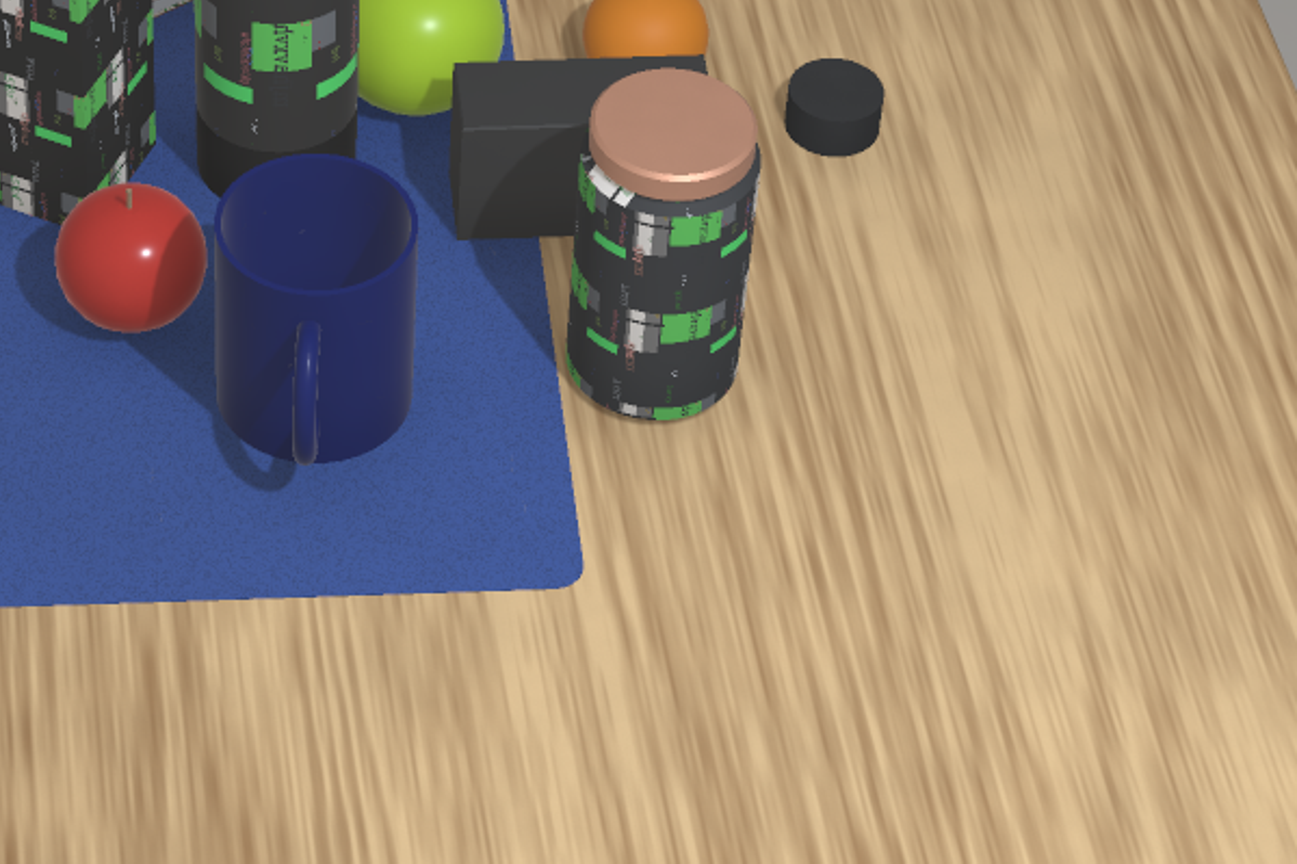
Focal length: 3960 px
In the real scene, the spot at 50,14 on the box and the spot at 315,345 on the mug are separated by 0.21 m, point to point.
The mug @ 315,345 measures 0.09 m across.
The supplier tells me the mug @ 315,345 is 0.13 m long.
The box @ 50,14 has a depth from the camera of 1.65 m.
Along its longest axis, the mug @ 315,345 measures 0.13 m.
